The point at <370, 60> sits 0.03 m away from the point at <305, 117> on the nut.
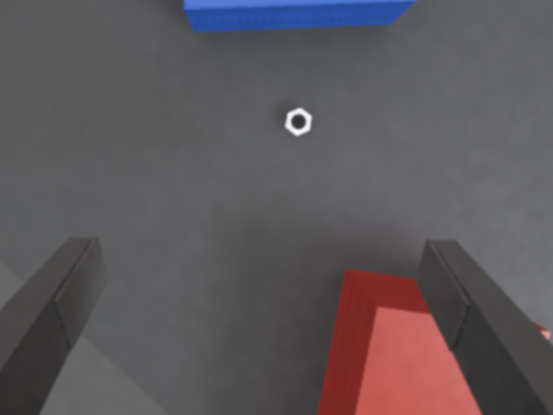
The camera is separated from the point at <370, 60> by 0.139 m.
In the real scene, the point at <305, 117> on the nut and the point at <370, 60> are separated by 0.03 m, point to point.
